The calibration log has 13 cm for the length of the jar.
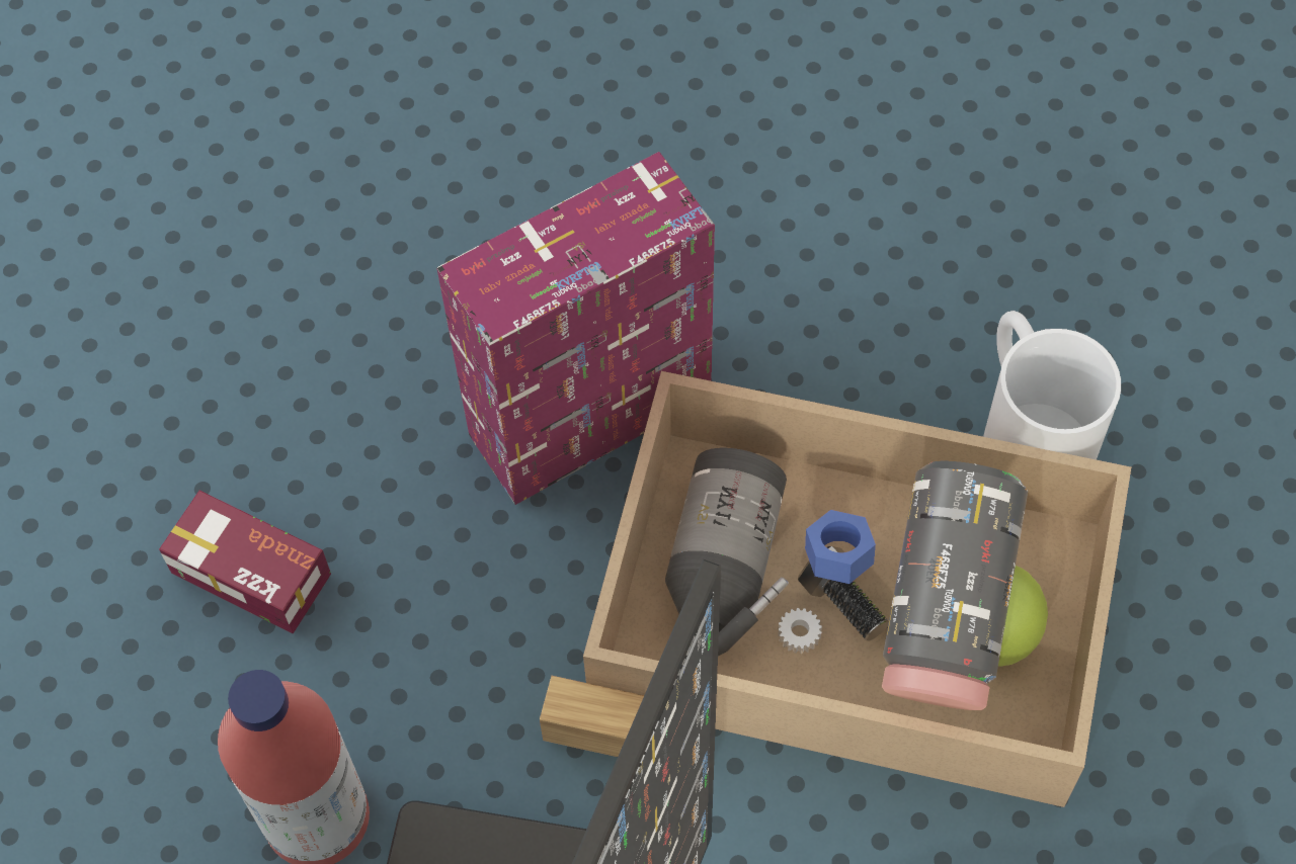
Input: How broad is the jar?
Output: 6.1 cm wide.
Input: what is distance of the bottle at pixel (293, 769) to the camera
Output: The camera is 108.4 cm from the bottle at pixel (293, 769).
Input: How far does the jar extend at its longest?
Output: It's 13 cm, as stated.
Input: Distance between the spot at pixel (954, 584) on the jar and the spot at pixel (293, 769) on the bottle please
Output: Straight line: 35.8 cm.
